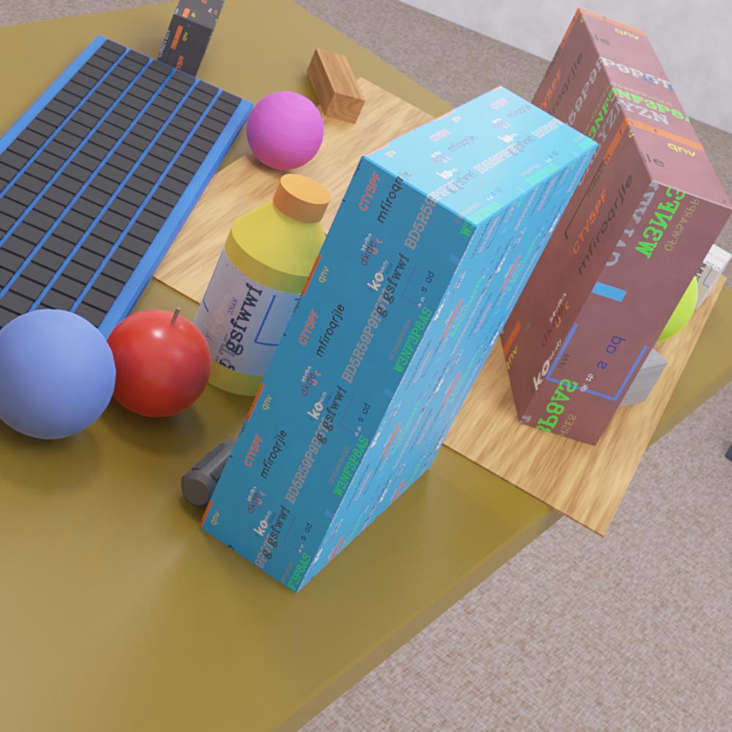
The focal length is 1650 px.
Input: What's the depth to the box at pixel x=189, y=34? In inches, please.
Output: about 49.5 inches
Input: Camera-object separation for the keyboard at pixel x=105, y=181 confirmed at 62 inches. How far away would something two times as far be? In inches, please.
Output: 124 inches
